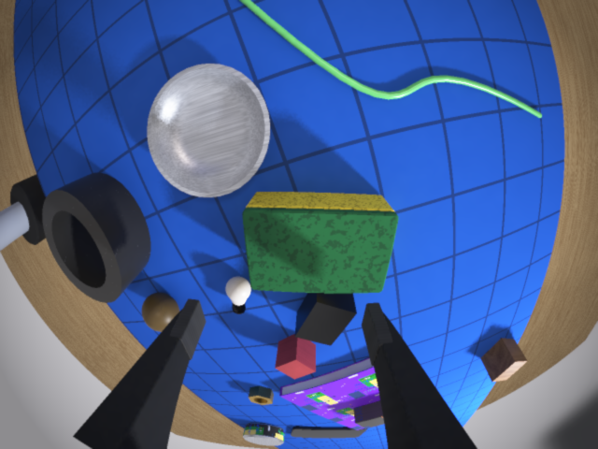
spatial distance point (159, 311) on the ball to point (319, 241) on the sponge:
16.2cm
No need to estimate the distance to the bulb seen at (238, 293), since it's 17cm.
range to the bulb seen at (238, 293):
17cm
